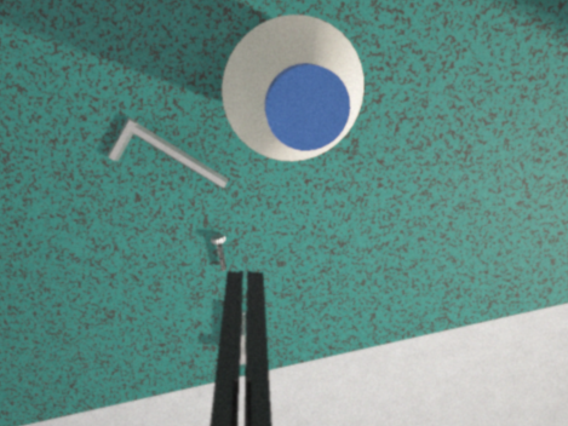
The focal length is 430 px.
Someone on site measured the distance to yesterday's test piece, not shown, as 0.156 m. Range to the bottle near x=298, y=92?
Close to 0.15 m.
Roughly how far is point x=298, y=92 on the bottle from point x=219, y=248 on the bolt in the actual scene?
Estimated: 0.226 m.
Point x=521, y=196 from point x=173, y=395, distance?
About 1.511 m.
